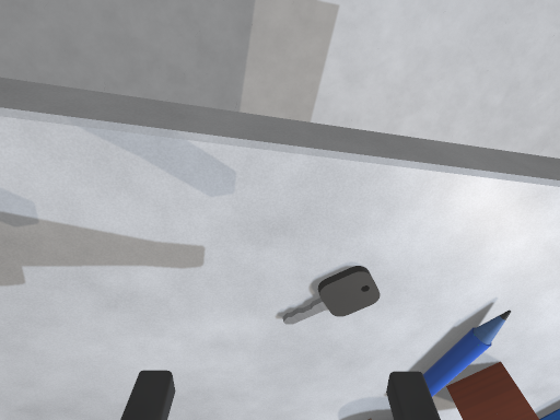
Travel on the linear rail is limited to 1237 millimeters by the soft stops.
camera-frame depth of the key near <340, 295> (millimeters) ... 175
